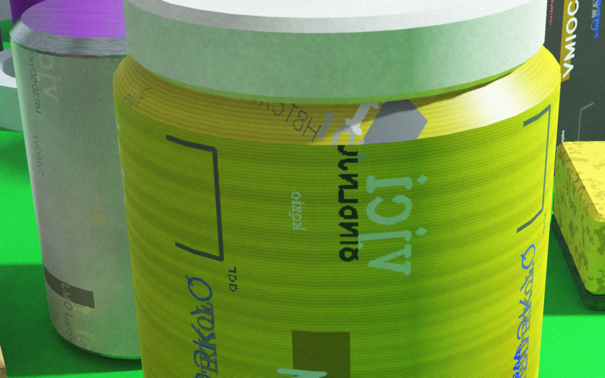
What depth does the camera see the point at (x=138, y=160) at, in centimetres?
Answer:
19.5 centimetres
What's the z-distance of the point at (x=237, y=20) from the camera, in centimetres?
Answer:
17.2 centimetres
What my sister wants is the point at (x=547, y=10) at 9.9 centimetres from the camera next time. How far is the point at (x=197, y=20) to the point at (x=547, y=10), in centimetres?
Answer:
28.6 centimetres
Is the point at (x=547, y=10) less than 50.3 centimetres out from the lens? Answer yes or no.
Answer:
yes
